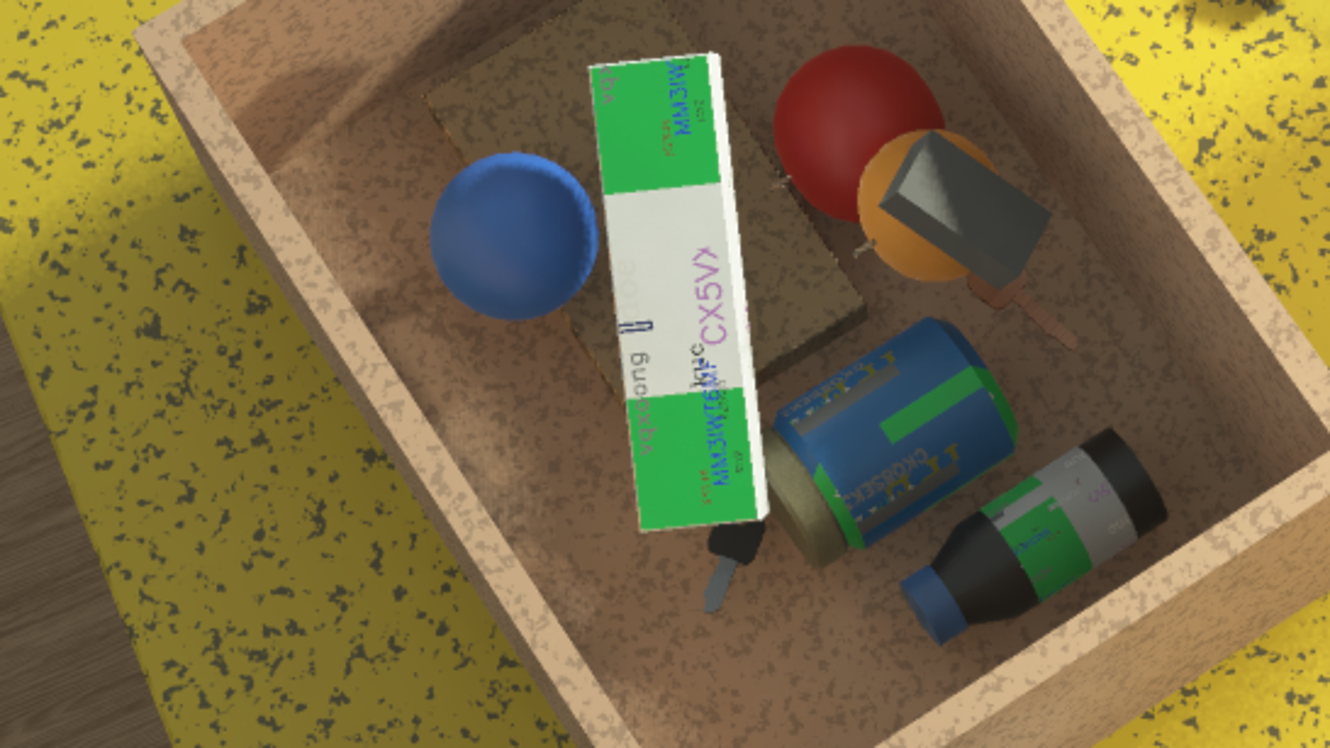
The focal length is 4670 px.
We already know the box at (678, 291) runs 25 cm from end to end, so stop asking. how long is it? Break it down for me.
Real size = 25.0 cm (from the question)
No estimate is needed, so the answer is 25.0 cm.
